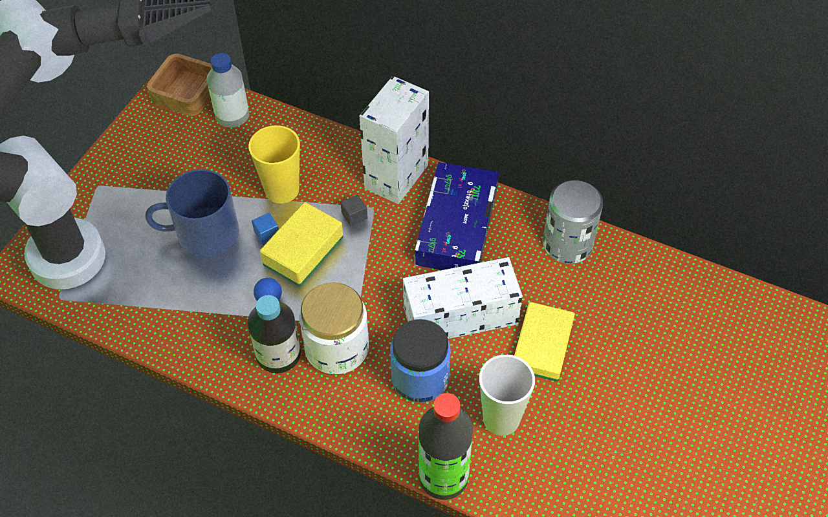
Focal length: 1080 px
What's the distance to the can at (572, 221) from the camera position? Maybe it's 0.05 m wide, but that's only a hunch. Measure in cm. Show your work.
Real size ≈ 7.2 cm
Opposite edges: (546, 216), (597, 226)
Apparent size = √((597 - 546)² + (226 - 216)²) = 52 px
Distance from the camera = focal length × real size / apparent size = 1080 × 7.2 / 52 = 149.5 cm
